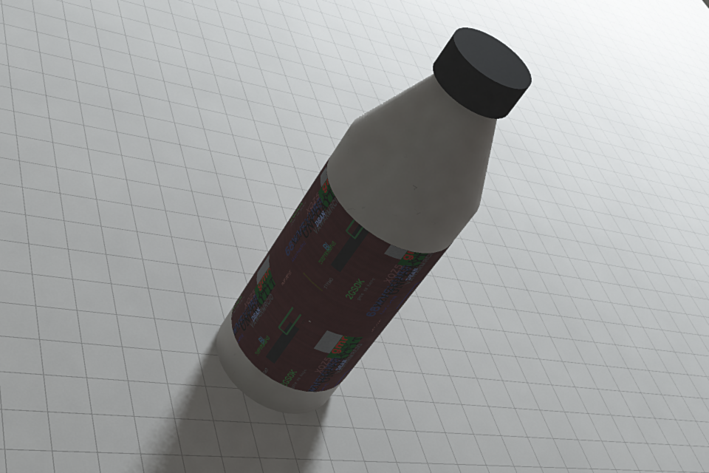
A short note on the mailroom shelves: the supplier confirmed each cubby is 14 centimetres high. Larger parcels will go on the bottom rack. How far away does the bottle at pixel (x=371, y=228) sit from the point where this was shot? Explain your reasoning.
True size ≈ 5.2 cm
Opposite edges: (318, 175), (434, 265)
Size in the image = √((434 − 318)² + (265 − 175)²) = 147 px
Focal length ≈ 1070 px
Depth = focal length × true size / size in the image = 1070 × 5.2 / 147 = 37.9 cm
